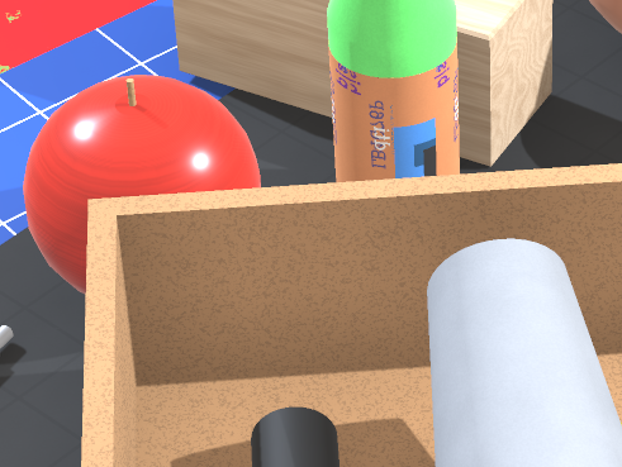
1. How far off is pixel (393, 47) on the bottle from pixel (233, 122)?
approximately 6.3 cm
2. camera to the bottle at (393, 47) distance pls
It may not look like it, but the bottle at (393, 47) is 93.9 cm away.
93.9 cm
